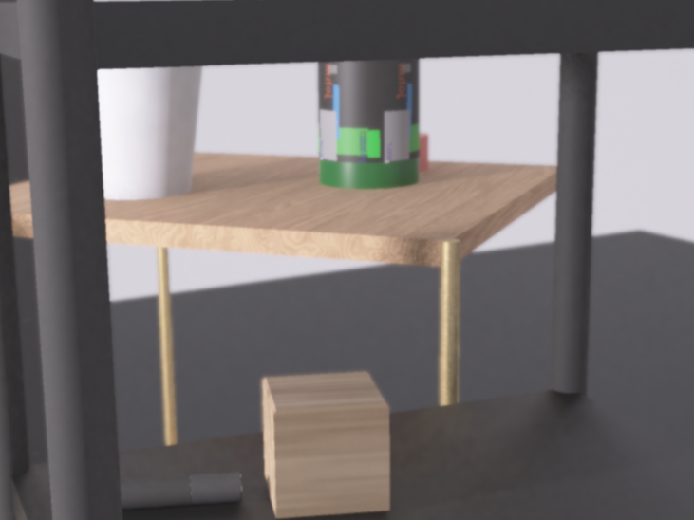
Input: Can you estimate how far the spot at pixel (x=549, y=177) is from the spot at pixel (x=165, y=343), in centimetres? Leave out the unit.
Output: 33.5
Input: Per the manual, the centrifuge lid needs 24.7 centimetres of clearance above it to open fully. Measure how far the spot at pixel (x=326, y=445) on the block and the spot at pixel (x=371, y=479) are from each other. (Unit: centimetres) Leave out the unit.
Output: 2.1
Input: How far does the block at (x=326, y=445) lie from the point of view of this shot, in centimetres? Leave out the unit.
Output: 41.9
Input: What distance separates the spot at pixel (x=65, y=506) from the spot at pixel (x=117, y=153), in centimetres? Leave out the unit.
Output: 40.2
